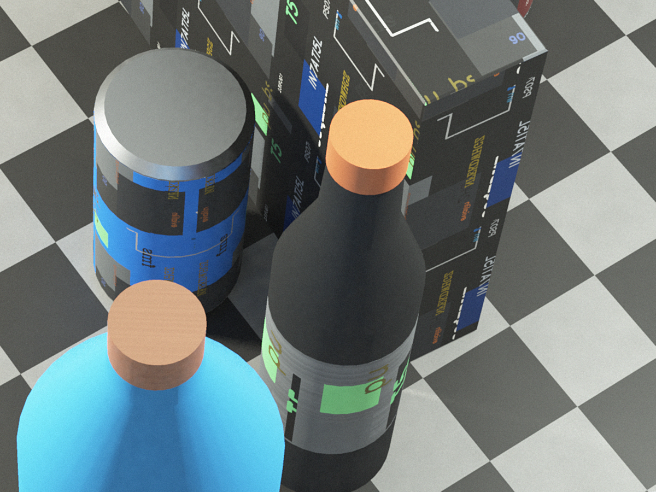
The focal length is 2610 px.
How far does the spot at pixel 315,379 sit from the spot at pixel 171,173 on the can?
About 10.2 centimeters.
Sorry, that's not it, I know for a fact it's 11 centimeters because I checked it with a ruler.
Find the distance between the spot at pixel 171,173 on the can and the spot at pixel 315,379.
11 centimeters.
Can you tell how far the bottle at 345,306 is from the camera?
About 106.3 centimeters.
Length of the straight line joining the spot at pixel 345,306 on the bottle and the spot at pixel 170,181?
About 11.5 centimeters.
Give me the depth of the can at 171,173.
About 113.1 centimeters.
